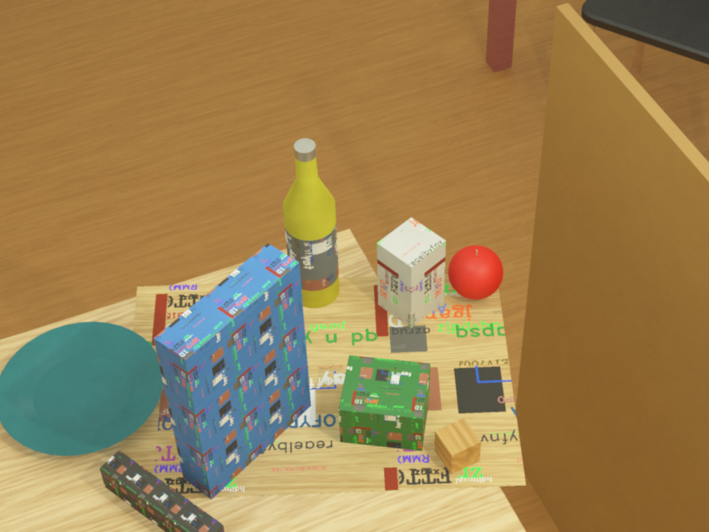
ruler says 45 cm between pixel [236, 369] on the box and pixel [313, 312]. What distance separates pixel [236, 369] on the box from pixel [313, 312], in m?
0.45 meters.
